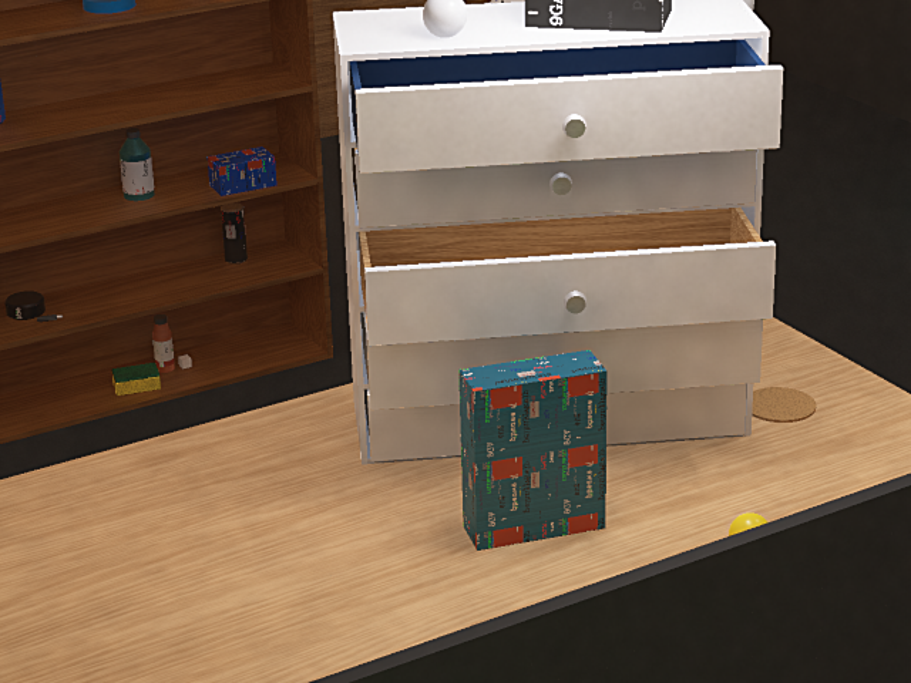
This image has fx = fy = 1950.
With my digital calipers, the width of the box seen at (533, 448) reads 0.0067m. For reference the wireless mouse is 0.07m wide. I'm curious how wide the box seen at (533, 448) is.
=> It looks closer to 0.17m, so I'd double-check that 0.0067m.
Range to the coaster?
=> Around 2.69m.
